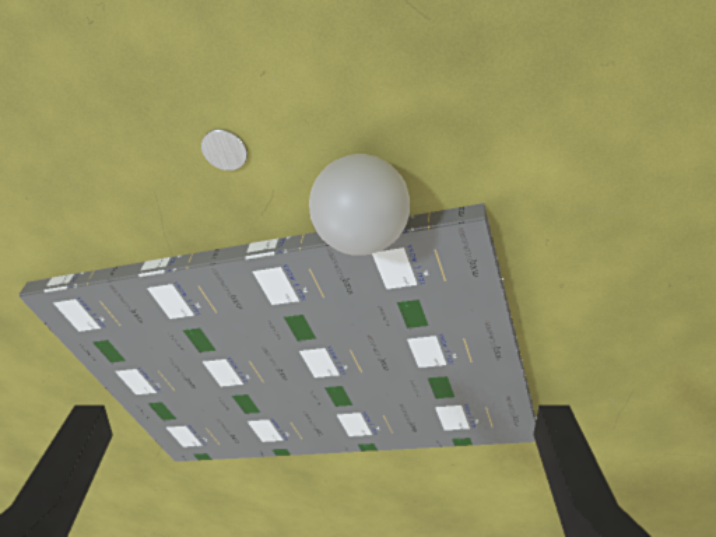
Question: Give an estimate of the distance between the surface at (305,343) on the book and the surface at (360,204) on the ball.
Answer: 12.1cm

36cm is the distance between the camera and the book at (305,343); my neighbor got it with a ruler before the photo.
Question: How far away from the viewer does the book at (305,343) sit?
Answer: 36cm

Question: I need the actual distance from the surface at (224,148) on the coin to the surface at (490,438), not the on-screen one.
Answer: 24.6cm

